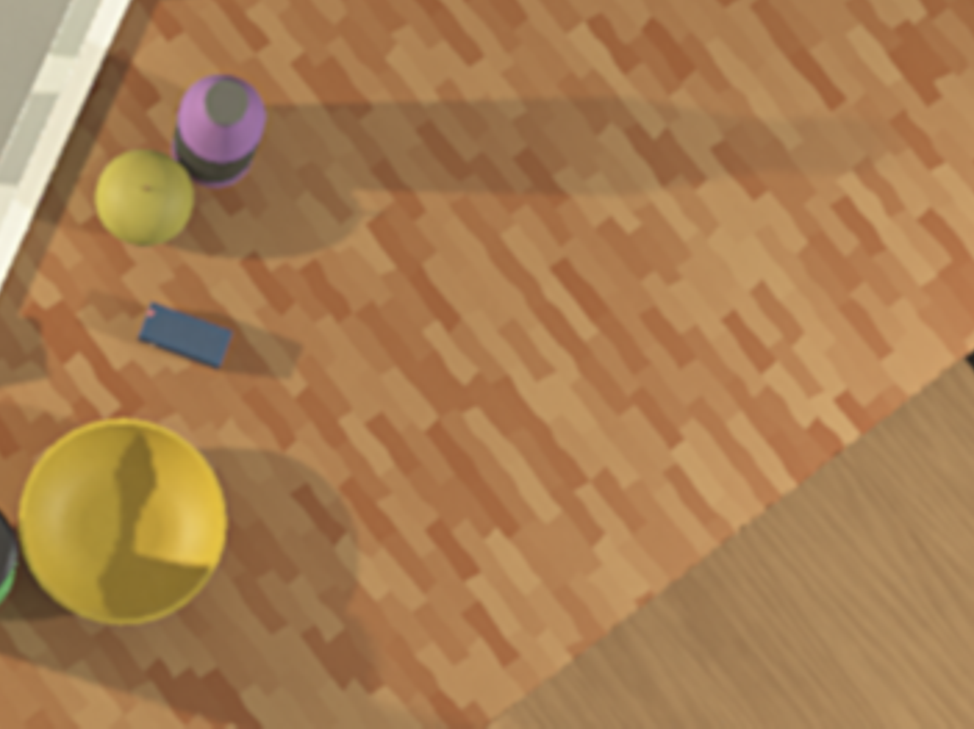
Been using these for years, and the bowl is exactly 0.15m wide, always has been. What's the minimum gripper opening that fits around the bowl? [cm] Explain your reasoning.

Real span = 15.0 cm (as stated)
Answer: 15.0 cm
